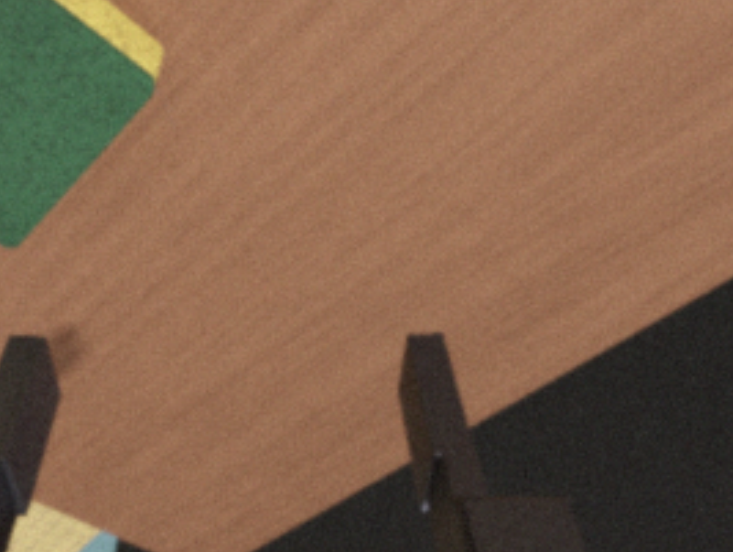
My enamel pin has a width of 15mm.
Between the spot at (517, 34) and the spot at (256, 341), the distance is 143mm.
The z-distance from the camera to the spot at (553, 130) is 230mm.
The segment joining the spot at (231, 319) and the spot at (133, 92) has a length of 110mm.
